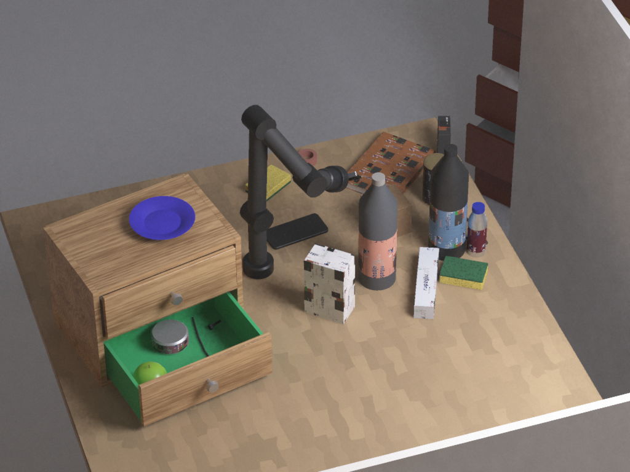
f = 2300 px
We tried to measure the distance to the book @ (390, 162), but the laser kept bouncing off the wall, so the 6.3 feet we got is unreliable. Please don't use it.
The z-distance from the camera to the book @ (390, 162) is 18.6 feet.
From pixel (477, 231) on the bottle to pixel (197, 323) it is 2.3 feet.
